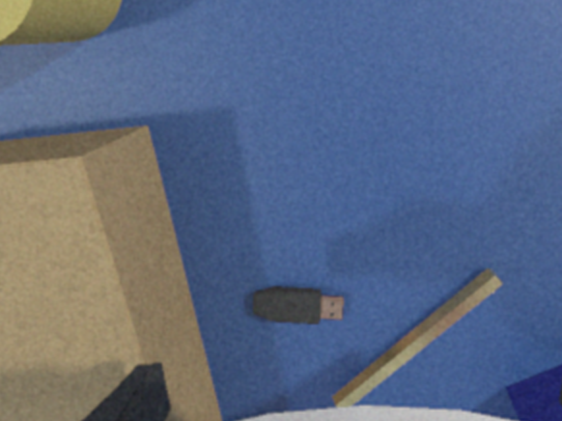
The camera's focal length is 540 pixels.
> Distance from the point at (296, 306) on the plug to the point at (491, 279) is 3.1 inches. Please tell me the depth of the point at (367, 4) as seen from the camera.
7.3 inches
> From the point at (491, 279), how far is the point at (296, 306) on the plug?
3.1 inches
